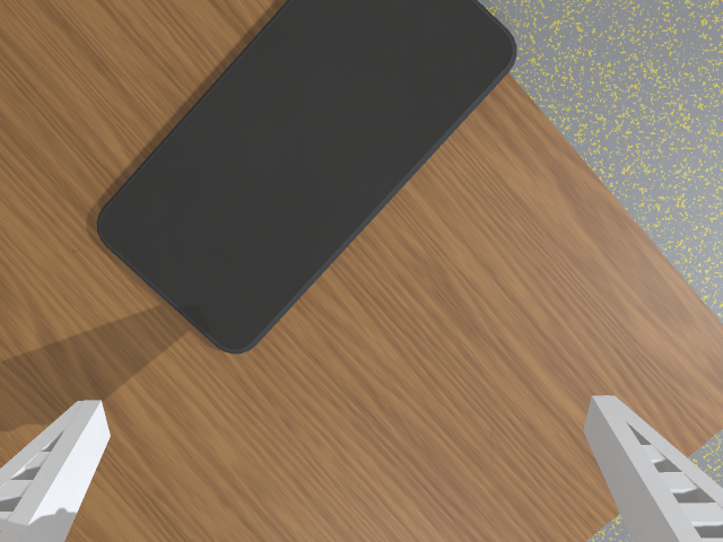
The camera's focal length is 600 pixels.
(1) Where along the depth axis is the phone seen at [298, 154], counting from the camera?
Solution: 22.2 centimeters.
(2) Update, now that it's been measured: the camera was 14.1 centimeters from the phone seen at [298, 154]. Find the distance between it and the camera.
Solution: 14.1 centimeters.
